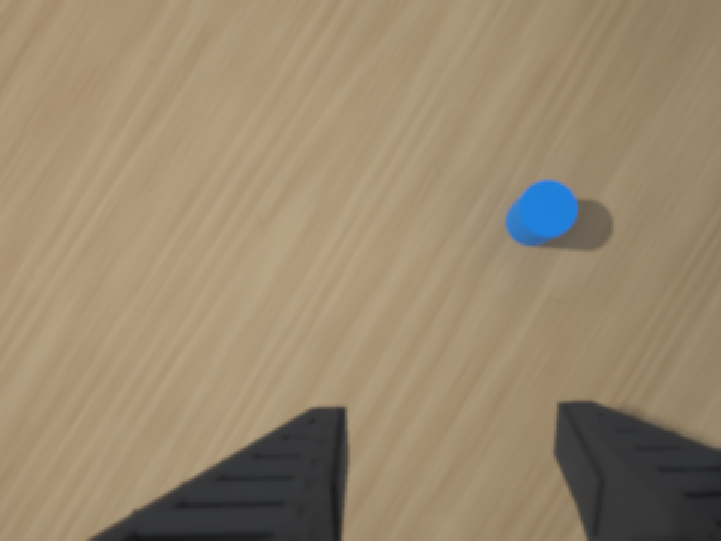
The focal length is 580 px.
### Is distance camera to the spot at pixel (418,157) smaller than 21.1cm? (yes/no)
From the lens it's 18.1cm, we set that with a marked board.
Yes.

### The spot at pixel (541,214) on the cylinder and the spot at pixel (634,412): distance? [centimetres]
Approximately 6.9cm.

